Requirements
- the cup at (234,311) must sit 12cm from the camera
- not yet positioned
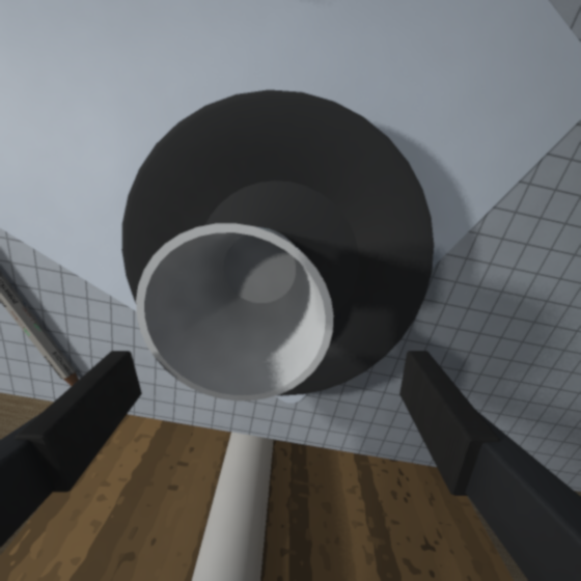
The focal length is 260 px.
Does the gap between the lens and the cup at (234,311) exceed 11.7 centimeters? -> Yes
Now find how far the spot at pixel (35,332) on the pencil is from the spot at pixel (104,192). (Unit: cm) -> The 3D distance between the spot at pixel (35,332) on the pencil and the spot at pixel (104,192) comes to 11.8 centimeters.
